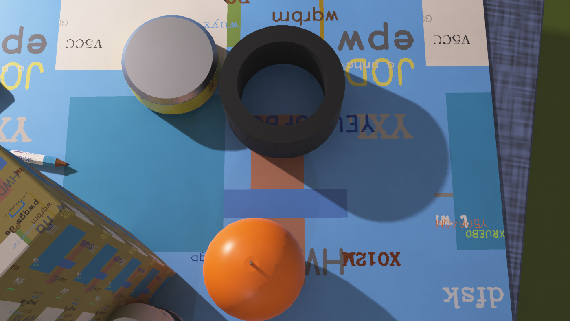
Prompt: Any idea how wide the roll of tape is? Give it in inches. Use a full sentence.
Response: In reality, the roll of tape is 4.1 inches wide.

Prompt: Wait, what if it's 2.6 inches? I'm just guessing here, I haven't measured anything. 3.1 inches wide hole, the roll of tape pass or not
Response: Nope

